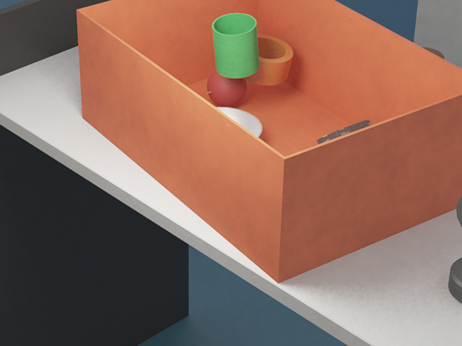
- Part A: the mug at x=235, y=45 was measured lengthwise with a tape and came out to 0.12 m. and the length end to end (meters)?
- 0.12 m.
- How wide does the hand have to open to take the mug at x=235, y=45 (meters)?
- Roughly 0.08 m.
